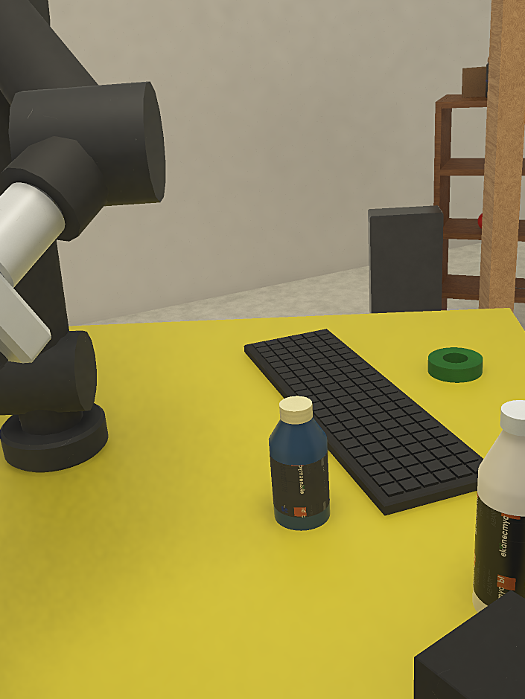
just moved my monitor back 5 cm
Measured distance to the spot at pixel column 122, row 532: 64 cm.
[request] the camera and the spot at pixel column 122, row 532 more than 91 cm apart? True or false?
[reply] false
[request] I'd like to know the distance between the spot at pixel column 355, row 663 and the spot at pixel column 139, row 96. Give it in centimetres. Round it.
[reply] 38 cm
